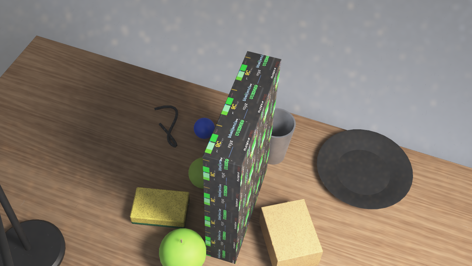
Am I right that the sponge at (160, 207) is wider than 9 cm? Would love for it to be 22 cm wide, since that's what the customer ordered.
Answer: no
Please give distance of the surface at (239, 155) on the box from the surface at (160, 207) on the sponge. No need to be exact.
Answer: around 32 cm
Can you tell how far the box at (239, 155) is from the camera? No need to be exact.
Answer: around 75 cm
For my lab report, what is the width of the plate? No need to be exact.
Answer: around 19 cm
